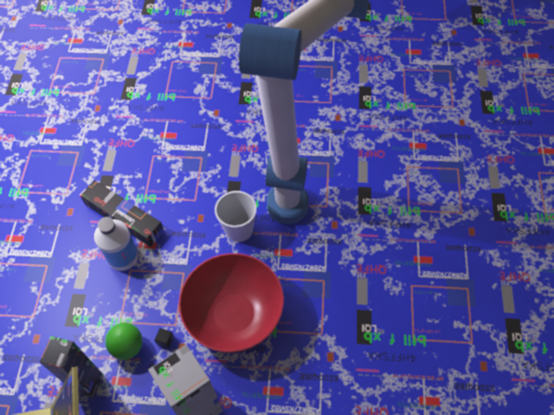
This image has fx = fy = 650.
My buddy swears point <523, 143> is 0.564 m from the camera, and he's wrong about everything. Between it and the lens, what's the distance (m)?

Approximately 1.419 m

